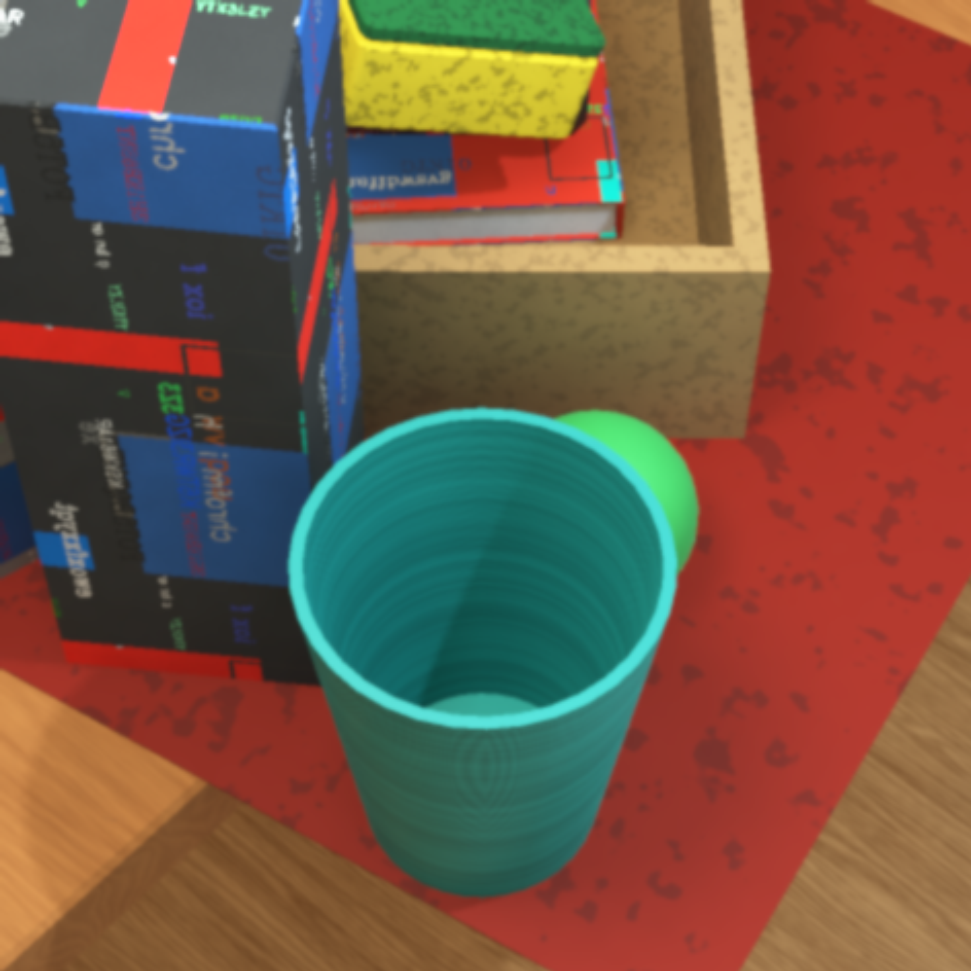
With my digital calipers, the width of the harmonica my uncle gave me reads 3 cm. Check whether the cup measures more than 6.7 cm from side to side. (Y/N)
Y
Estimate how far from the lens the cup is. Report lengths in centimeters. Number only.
62.4
